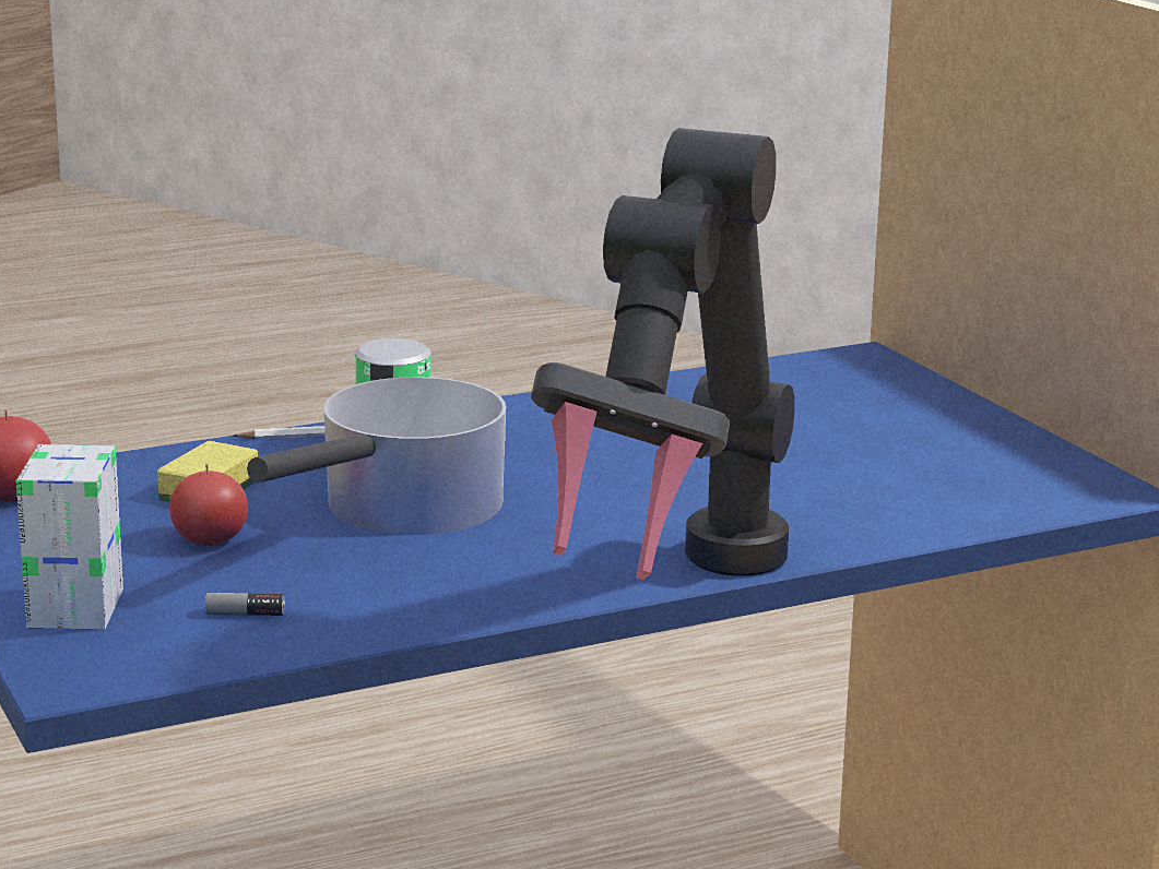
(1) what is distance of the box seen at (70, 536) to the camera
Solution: Roughly 1.94 m.
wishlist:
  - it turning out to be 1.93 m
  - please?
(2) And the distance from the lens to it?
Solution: Roughly 1.94 m.
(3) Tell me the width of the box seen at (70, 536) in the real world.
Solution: Roughly 0.09 m.
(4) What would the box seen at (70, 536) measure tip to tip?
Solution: Roughly 0.15 m.
